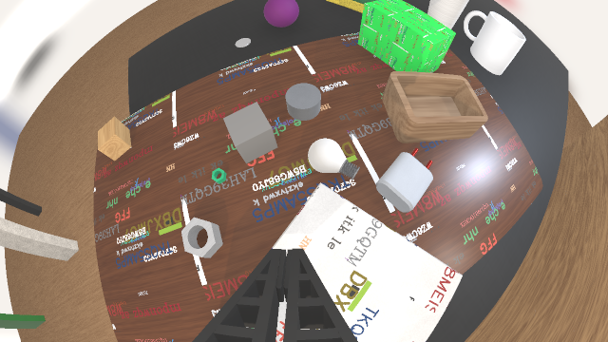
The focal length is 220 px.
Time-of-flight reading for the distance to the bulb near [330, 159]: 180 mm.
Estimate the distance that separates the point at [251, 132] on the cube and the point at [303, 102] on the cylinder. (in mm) approximately 65 mm
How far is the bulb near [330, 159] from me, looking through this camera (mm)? 180 mm
